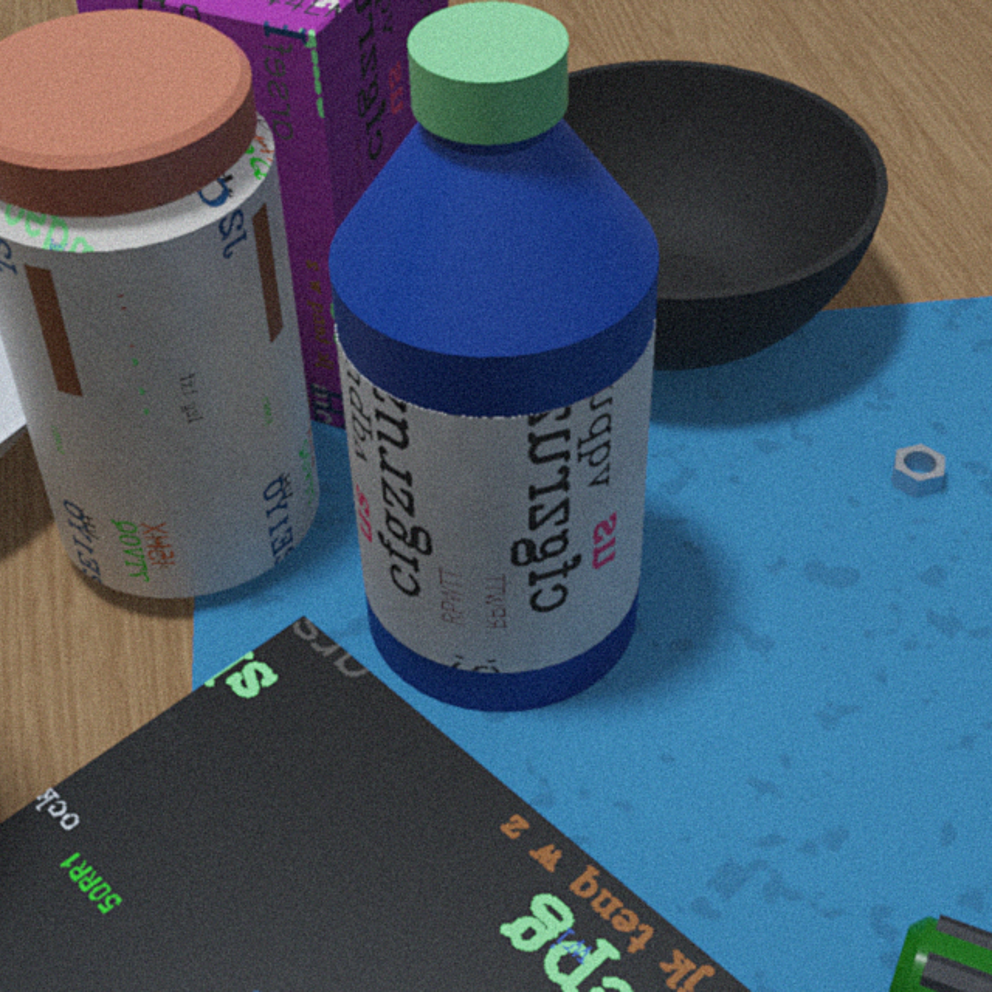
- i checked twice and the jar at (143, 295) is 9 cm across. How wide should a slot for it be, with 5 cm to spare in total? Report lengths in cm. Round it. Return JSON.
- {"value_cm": 14}
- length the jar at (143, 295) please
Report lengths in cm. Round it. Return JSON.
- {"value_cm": 19}
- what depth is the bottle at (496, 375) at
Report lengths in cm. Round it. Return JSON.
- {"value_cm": 43}
